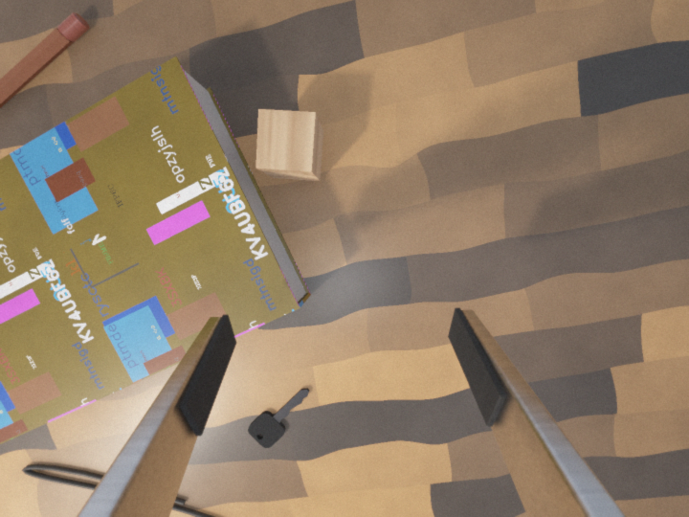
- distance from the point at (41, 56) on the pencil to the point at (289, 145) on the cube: 0.16 m
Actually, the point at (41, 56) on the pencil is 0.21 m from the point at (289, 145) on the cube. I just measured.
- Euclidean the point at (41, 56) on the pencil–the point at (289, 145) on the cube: 0.21 m
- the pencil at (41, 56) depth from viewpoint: 0.217 m
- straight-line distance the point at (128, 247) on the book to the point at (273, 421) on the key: 0.172 m
